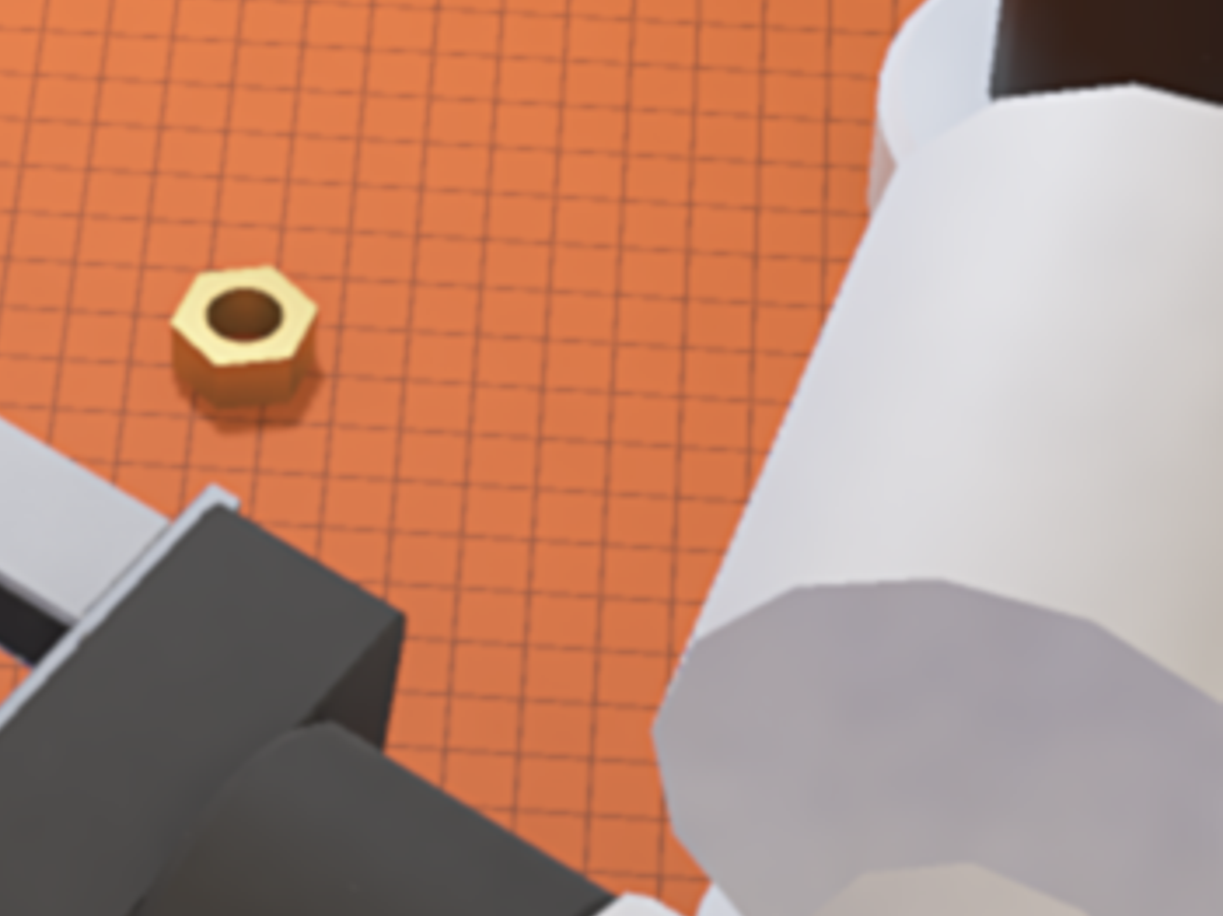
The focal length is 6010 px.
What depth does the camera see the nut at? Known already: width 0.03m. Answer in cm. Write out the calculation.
True size ≈ 3.0 cm (your figure)
Opposite edges: (172, 337), (316, 337)
Size in pixels = 316 − 172 = 144 px
Depth = focal length × true size ÷ size in pixels = 6010 × 3.0 ÷ 144 = 125.2 cm
